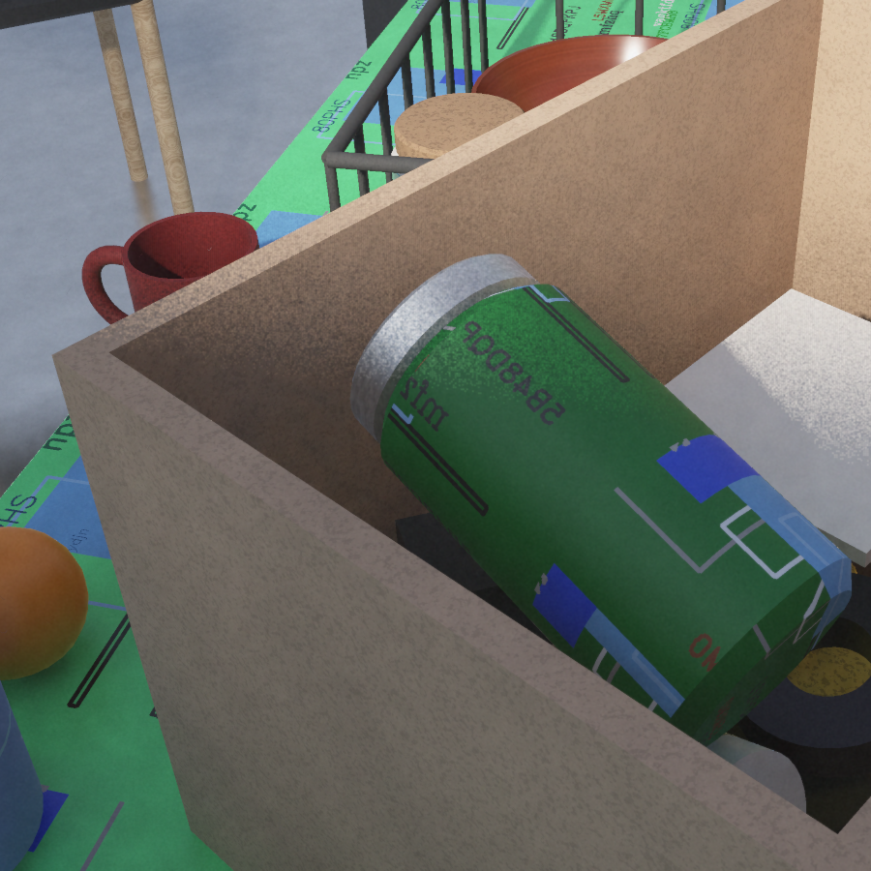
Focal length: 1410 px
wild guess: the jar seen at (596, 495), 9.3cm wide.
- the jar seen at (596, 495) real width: 7.1cm.
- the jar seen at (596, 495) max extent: 14.9cm.
